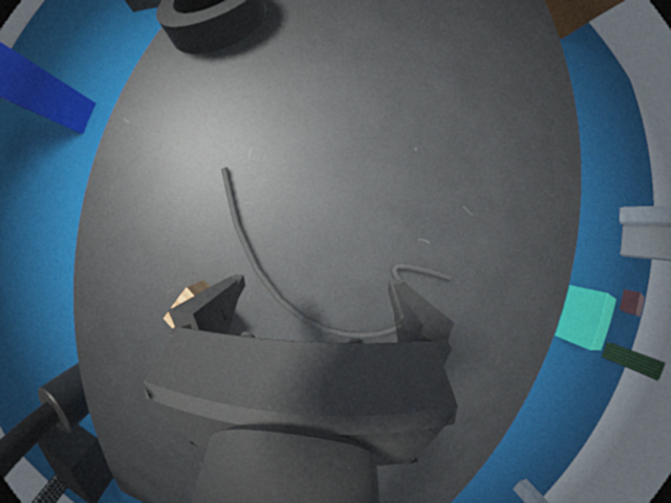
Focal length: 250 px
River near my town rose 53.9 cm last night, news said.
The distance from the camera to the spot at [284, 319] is 20.7 cm.
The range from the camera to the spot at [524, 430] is 111.4 cm.
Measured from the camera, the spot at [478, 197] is 22.3 cm away.
